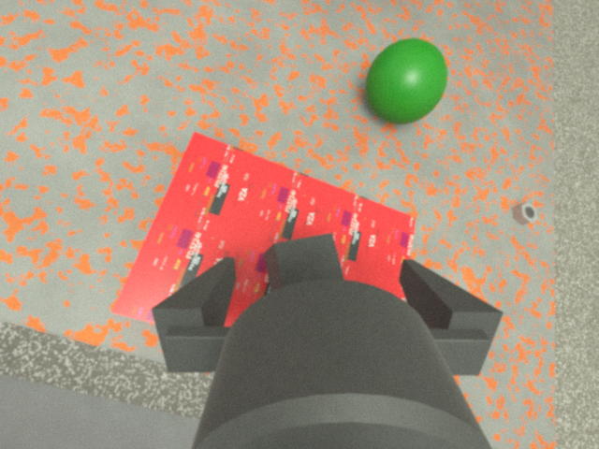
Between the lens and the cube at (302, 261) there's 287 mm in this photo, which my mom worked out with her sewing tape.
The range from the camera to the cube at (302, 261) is 287 mm.
